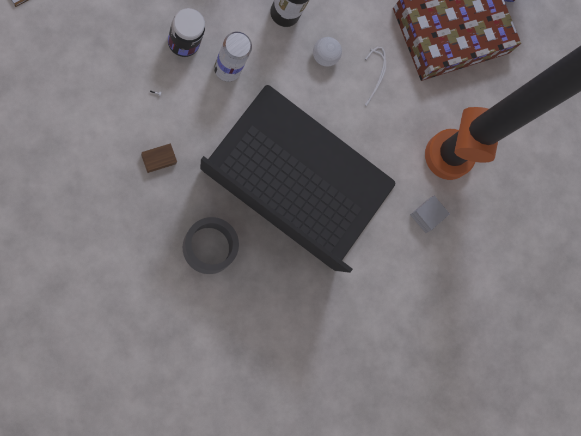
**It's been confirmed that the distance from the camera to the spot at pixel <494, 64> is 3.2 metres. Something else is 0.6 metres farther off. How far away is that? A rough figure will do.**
3.8 metres

